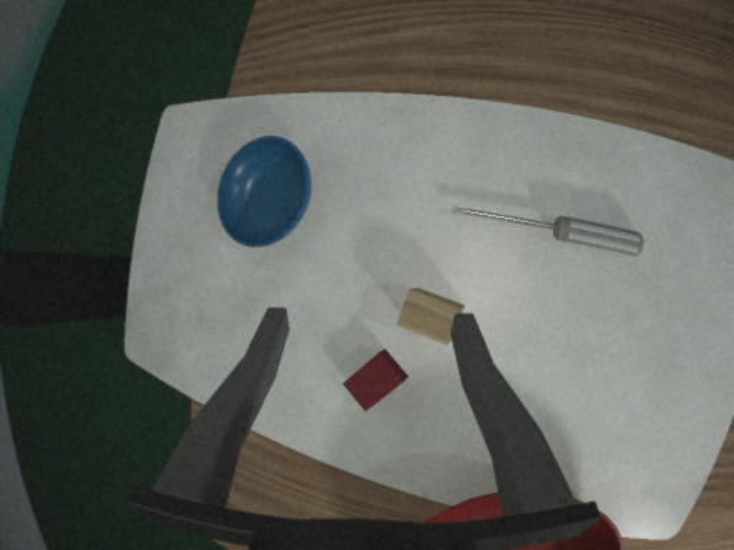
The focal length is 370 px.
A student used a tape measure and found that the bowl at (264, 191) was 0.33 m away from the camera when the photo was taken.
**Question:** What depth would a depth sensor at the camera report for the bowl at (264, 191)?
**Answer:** 0.33 m.

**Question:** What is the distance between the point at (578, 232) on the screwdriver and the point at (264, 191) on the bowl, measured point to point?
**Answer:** 0.268 m.

